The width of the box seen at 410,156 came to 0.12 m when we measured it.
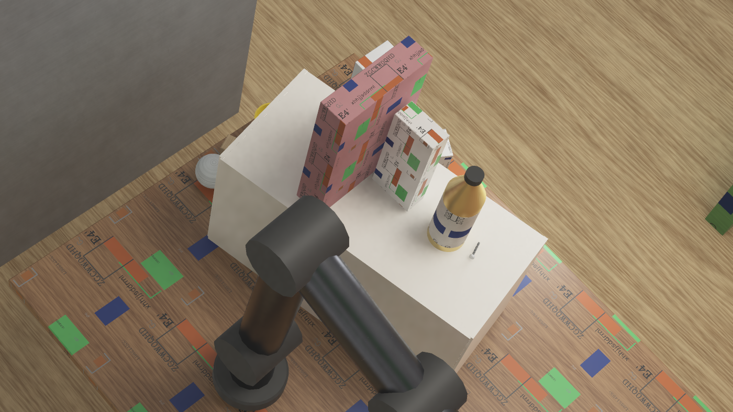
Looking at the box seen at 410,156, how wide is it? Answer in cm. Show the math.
Real span ≈ 12.0 cm (as stated)
So the width is 12.0 cm.
